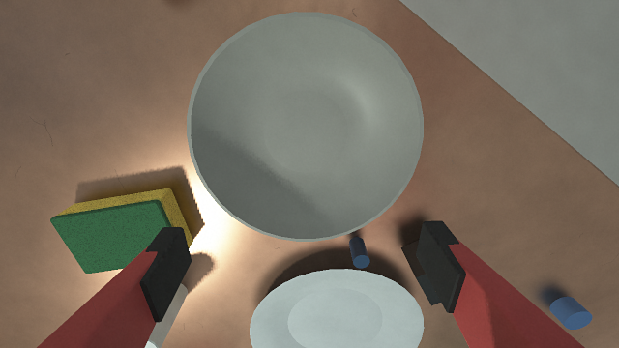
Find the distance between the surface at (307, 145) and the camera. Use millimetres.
about 250 mm
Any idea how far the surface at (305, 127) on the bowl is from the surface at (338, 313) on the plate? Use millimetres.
about 243 mm
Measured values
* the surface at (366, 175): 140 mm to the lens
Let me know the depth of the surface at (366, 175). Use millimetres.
140 mm
